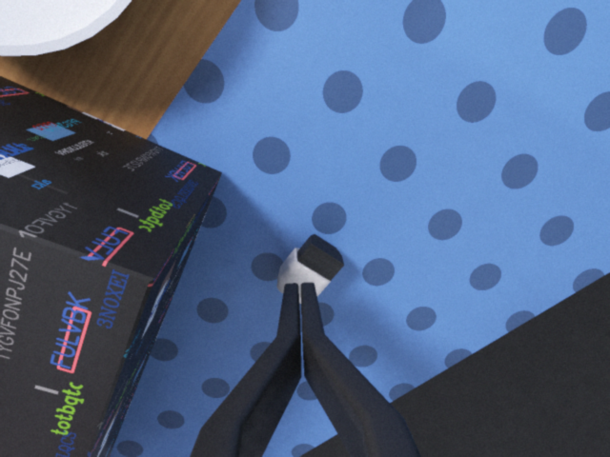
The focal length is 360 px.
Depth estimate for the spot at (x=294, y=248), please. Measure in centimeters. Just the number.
17.9
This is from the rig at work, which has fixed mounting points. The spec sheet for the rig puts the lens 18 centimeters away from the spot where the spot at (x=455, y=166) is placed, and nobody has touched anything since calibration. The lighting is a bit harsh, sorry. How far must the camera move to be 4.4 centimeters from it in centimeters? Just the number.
13.6
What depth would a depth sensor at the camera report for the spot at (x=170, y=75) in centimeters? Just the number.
15.9
